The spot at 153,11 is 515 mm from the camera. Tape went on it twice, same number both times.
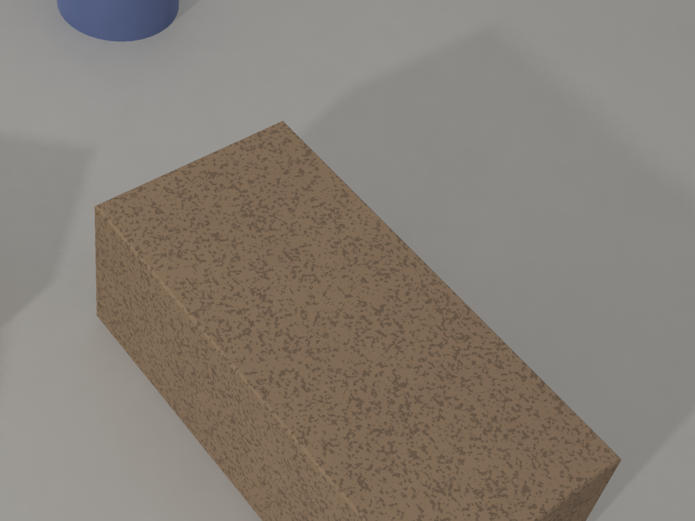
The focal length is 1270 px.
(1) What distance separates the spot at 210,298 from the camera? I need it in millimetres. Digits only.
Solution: 370
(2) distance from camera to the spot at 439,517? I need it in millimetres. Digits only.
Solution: 334
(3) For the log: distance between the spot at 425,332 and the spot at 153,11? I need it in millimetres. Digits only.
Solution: 214
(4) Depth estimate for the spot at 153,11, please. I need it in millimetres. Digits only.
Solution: 515
